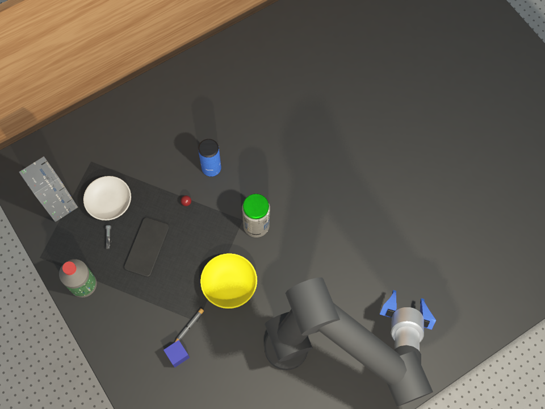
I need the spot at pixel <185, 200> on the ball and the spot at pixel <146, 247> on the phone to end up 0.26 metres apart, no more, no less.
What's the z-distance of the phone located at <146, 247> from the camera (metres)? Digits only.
1.98
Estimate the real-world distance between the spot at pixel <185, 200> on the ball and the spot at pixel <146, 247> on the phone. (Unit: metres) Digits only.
0.16
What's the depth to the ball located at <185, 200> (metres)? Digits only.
2.01
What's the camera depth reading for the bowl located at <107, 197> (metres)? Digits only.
2.03
